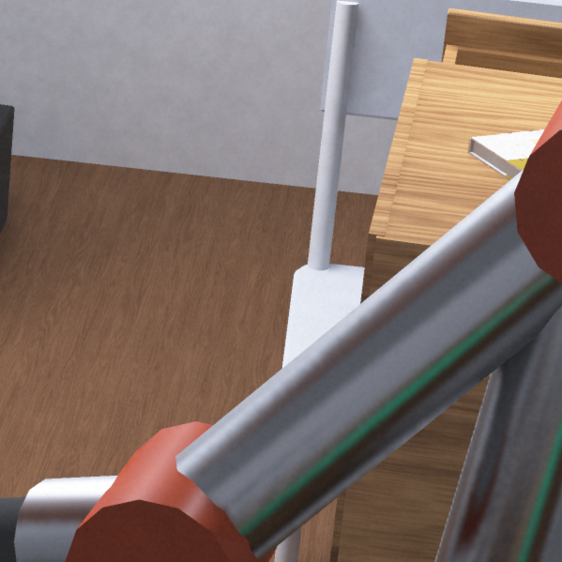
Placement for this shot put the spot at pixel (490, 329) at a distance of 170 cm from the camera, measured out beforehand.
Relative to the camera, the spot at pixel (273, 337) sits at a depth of 635 cm.
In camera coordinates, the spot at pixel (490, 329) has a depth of 170 cm.
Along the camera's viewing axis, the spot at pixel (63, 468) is 566 cm out.
